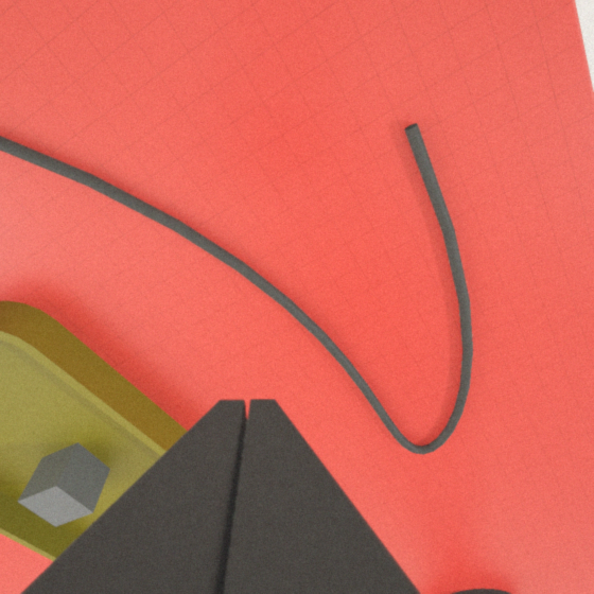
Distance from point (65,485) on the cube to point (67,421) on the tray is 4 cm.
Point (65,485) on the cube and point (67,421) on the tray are 4 cm apart.
